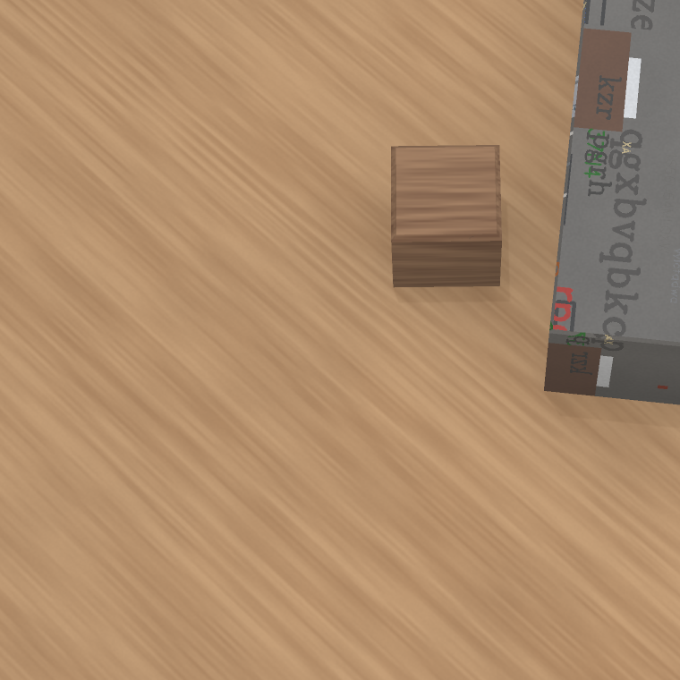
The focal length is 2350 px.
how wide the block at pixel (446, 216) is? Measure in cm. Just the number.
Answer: 2.9
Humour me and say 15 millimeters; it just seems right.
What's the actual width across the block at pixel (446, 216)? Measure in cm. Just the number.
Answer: 2.9
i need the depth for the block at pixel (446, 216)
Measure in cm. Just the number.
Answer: 62.3
